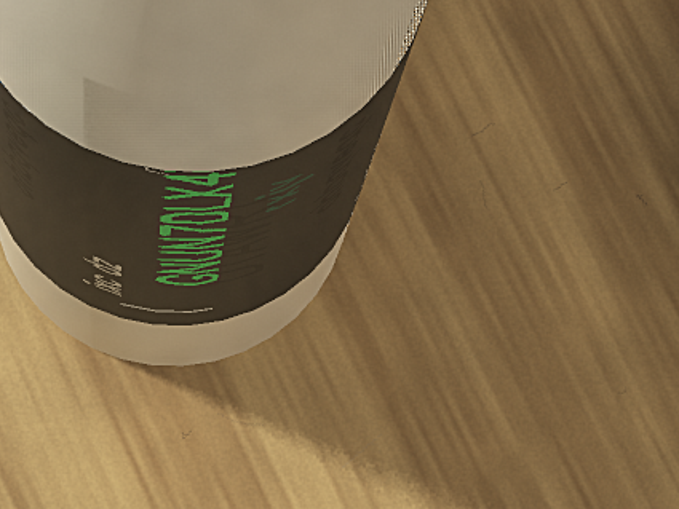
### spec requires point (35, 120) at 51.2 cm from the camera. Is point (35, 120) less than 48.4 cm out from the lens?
Yes

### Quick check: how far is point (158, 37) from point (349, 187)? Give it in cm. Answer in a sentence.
Between point (158, 37) and point (349, 187), the distance is 11.3 cm.

